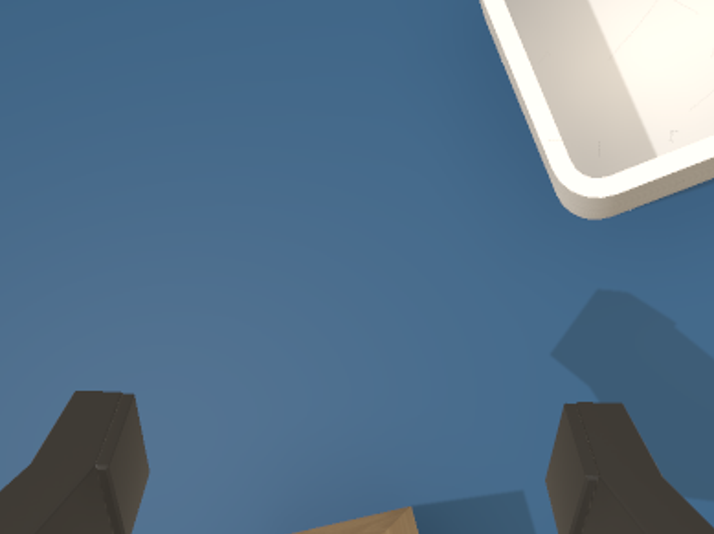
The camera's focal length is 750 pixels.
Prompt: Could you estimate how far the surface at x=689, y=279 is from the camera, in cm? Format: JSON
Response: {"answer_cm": 23.6}

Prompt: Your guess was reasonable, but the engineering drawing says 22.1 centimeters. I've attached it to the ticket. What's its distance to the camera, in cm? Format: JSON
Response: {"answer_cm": 22.1}

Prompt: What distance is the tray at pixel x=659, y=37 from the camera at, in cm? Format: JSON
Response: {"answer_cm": 22.7}

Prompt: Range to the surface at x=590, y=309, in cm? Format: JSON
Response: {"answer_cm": 22.8}

